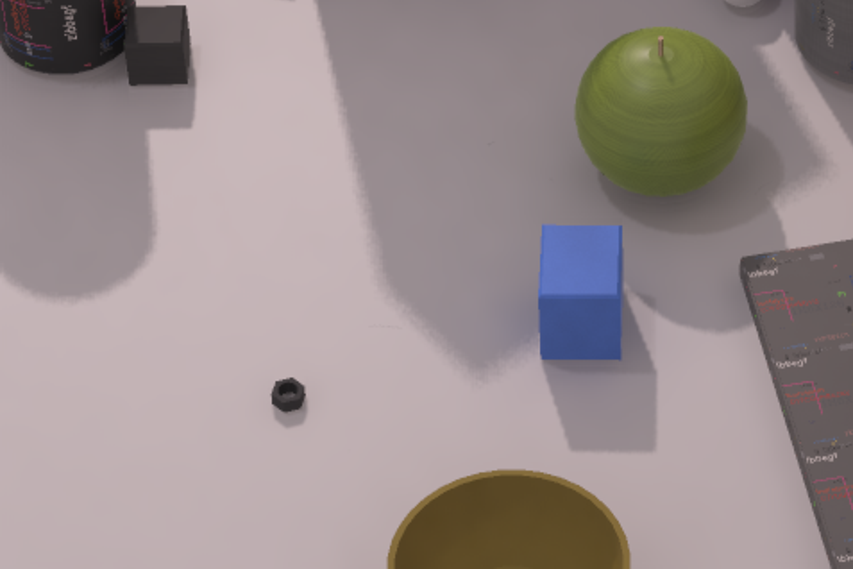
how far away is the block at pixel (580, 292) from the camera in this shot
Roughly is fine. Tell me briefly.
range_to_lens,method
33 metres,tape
33 metres can't be right. It looks like about 1.7 metres.
